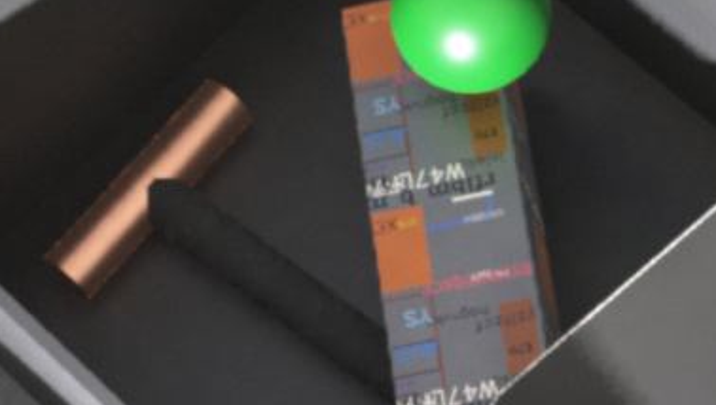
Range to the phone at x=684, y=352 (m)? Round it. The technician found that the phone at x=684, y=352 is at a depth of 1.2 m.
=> I'll go with the given 1.2 m.
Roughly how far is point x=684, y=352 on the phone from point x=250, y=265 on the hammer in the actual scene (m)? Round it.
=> Straight line: 0.2 m.
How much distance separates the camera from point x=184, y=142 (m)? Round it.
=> That's 1.4 m.
